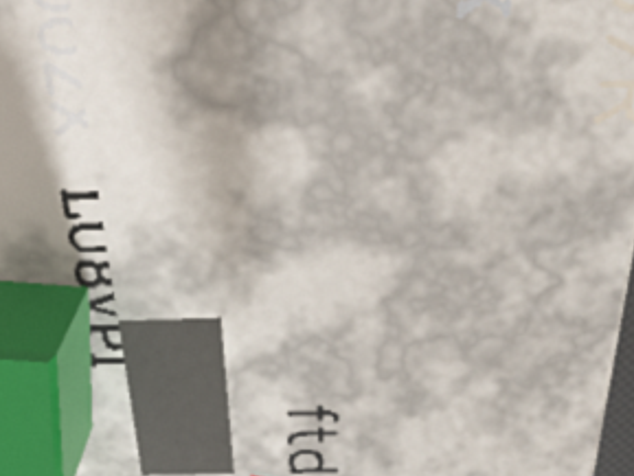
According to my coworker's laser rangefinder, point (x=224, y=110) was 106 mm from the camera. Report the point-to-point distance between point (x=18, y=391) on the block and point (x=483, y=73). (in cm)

7.7 cm

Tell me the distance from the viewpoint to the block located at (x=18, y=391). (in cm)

10 cm

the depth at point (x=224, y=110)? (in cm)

10.6 cm

